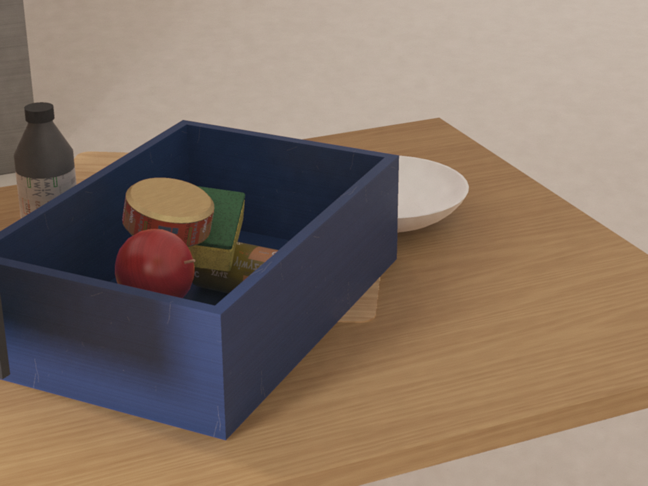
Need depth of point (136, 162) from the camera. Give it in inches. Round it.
53 inches

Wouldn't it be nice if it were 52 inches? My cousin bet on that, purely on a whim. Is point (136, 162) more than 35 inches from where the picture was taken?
Yes

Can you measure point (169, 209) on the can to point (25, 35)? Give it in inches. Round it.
94 inches

